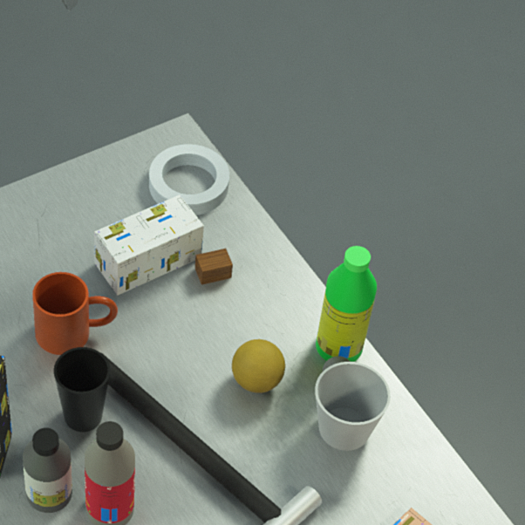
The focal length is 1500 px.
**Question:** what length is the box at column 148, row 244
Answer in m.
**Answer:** 0.15 m

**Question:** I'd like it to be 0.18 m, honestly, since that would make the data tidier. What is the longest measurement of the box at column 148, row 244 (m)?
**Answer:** 0.15 m

